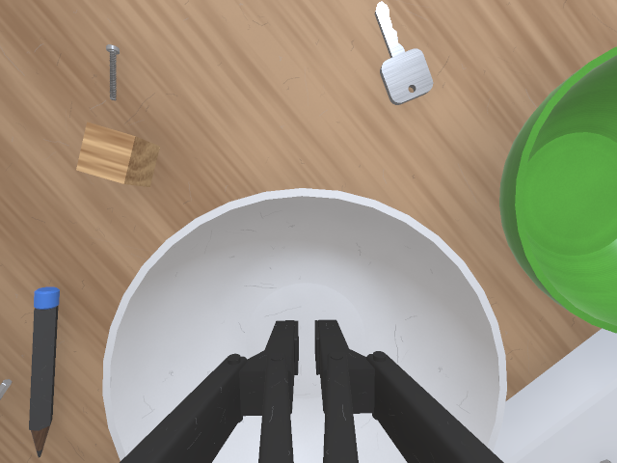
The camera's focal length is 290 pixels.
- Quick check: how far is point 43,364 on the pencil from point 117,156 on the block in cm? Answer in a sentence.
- Measured in 3D, the distance from point 43,364 on the pencil to point 117,156 on the block is 12.1 centimeters.
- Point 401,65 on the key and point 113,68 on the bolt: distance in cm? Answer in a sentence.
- Measured point to point, point 401,65 on the key and point 113,68 on the bolt are 14.8 centimeters apart.
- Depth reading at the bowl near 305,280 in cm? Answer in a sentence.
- The camera depth at the bowl near 305,280 is 15.9 centimeters.
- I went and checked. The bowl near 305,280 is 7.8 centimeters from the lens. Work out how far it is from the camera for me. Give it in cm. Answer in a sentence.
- The camera is separated from the bowl near 305,280 by 7.8 centimeters.
